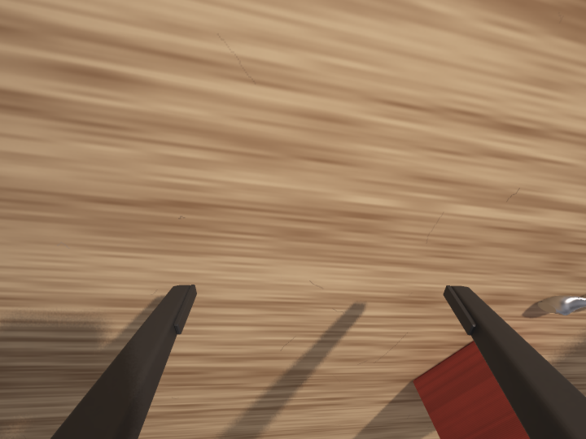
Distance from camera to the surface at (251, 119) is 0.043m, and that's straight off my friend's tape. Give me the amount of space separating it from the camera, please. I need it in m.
0.043m

